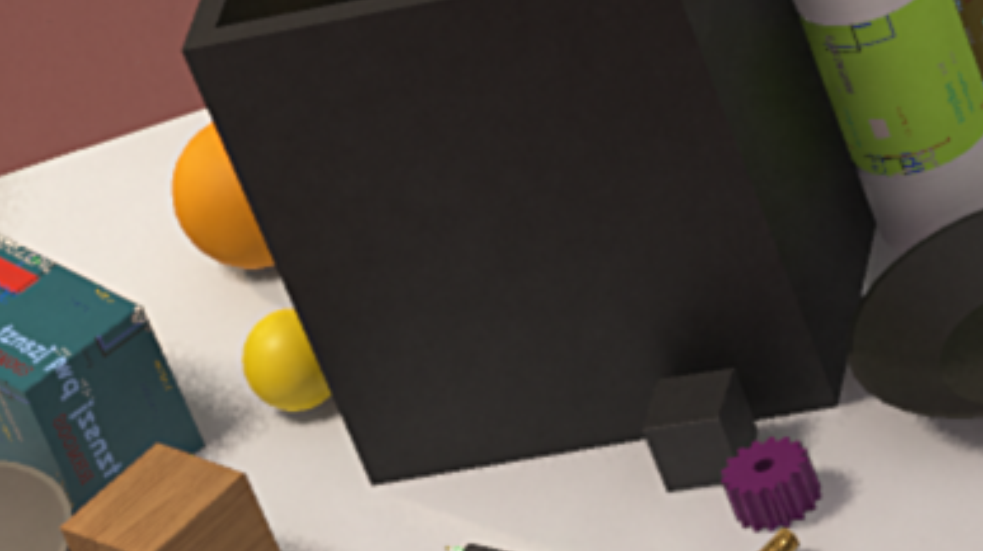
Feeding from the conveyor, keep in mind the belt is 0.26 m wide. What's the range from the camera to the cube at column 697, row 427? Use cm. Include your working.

Actual size ≈ 4.5 cm
Endpoints: (646, 438), (755, 422)
Size in pixels = √((755 − 646)² + (438 − 422)²) = 110 px
Focal length ≈ 6490 px
Depth = focal length × actual size / size in pixels = 6490 × 4.5 / 110 = 265.5 cm
